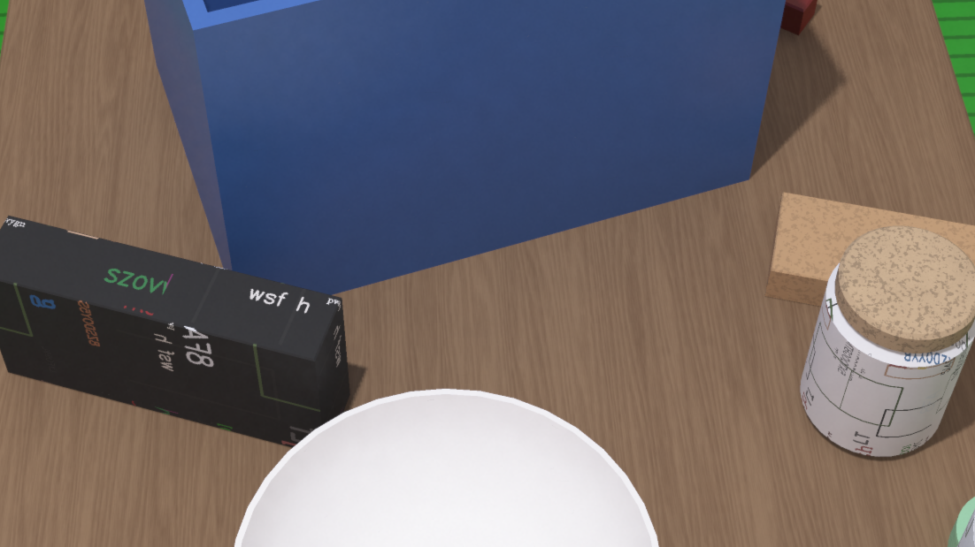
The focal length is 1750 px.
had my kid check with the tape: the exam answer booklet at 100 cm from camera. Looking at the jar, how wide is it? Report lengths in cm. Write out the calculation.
Depth ≈ 83.3 cm
Edge pixels: (819, 312), (961, 369)
Size in pixels = √((961 - 819)² + (369 - 312)²) = 153 px
Real size = depth · size in pixels / focal length = 83.3 · 153 / 1750 = 7.3 cm
